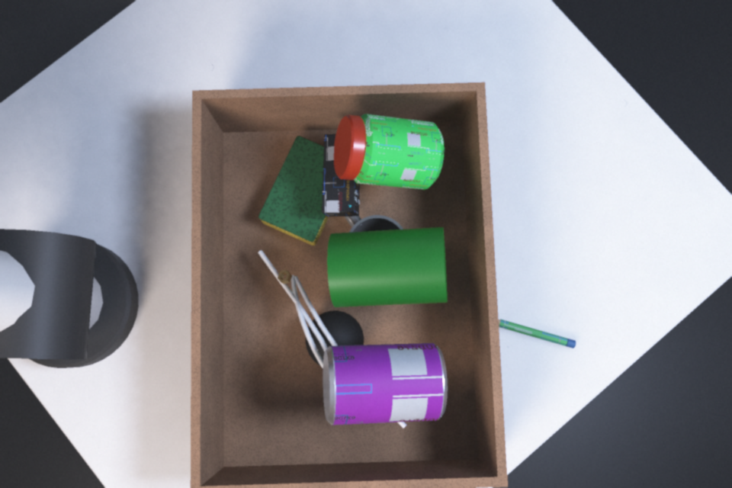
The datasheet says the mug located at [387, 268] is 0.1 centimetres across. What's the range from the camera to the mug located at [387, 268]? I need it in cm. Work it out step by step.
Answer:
0.1 centimetres can't be right, so I'll go by the picture.
Physical size ≈ 7.1 cm
Edge pixels: (384, 230), (388, 304)
Apparent size = √((388 - 384)² + (304 - 230)²) = 74 px
Focal length ≈ 730 px
Distance from the camera = focal length × physical size / apparent size = 730 × 7.1 / 74 = 70.0 cm
